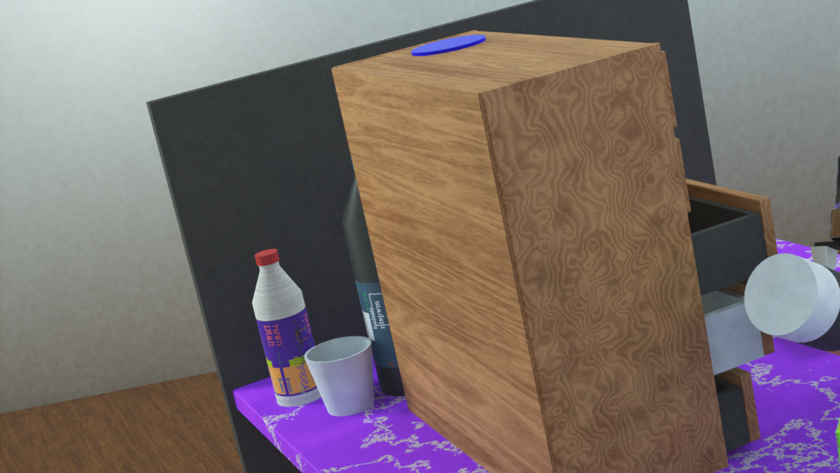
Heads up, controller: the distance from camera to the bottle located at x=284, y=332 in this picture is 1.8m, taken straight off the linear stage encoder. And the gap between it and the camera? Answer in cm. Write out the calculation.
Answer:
Distance from the camera = 180.0 cm (as stated)
No estimate is needed, so the answer is 180.0 cm.
